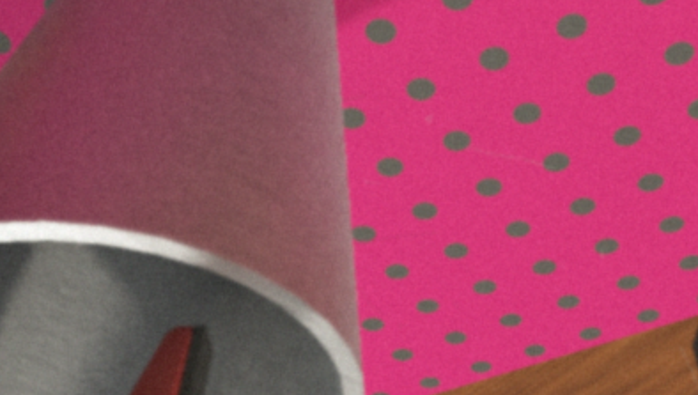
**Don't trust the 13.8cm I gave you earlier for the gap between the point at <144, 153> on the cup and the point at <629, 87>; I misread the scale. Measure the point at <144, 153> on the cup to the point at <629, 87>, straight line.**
About 15.4cm

